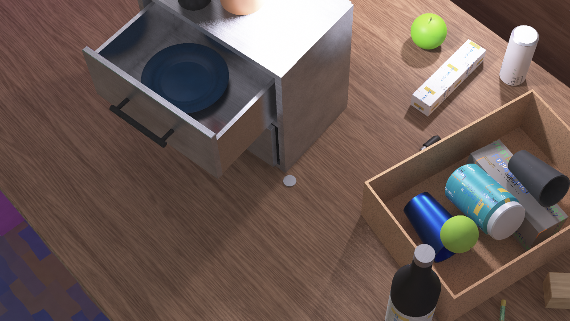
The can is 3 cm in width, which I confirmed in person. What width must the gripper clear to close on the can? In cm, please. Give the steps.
Actual size = 3.0 cm, as given
There's nothing to calculate: the width is 3.0 cm.
